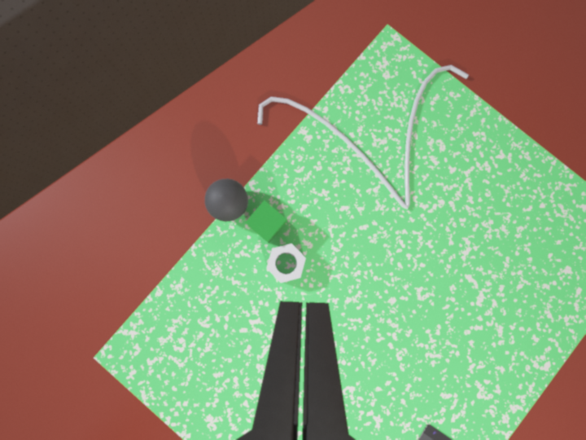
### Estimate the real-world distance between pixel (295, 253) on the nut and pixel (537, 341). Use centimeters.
24 cm

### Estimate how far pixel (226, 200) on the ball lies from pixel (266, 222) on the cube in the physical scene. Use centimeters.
4 cm

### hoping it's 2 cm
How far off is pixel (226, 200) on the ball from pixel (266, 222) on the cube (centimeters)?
4 cm

